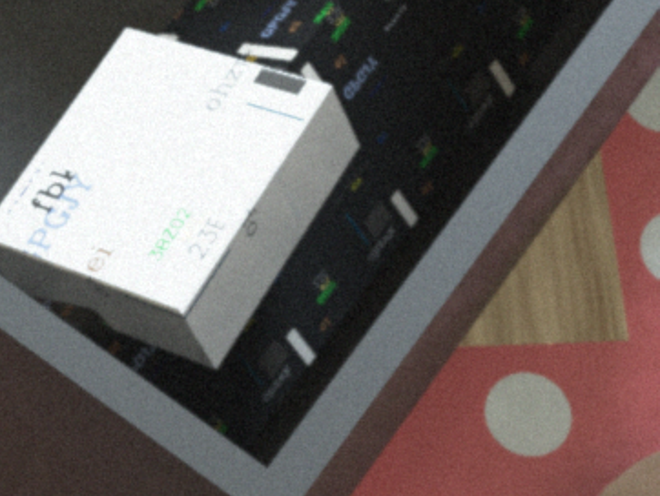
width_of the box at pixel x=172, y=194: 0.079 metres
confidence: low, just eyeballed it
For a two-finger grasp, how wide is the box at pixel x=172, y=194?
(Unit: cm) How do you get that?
Depth ≈ 59.4 cm
Edge pixels: (64, 117), (285, 259)
Size in the image = √((285 − 64)² + (259 − 117)²) = 263 px
Focal length ≈ 2140 px
Real size = depth × size in the image / focal length = 59.4 × 263 / 2140 = 7.3 cm
